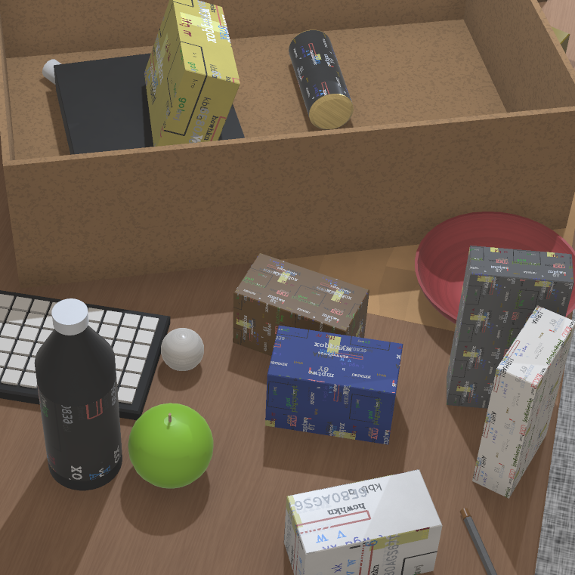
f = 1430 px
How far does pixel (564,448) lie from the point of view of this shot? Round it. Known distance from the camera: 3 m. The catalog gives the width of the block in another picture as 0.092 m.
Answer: 3 m
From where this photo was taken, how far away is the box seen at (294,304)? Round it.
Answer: 1.9 m
